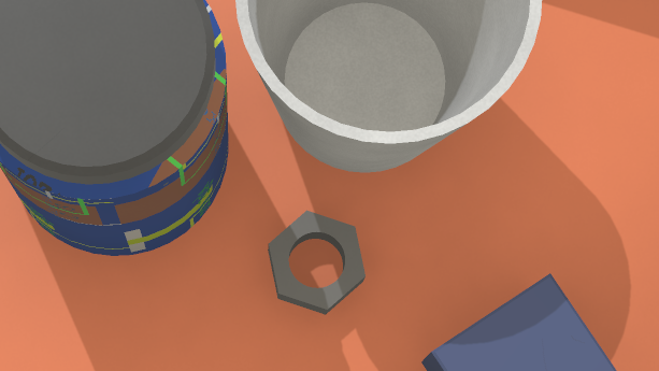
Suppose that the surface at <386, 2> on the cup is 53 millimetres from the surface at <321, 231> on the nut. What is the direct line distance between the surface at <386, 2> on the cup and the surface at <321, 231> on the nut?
53 millimetres
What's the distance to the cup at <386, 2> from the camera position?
468 millimetres
